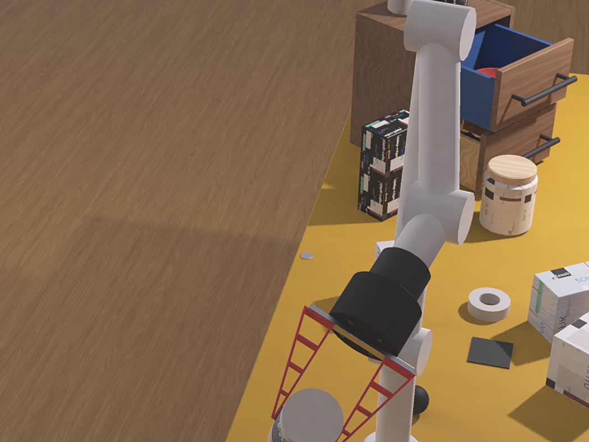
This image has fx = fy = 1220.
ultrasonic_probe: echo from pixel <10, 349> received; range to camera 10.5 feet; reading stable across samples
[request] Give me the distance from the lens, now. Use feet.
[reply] 10.5
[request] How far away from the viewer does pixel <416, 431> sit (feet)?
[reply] 5.4
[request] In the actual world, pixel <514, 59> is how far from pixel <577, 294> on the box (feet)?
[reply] 2
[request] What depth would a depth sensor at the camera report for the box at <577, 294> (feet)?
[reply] 5.9
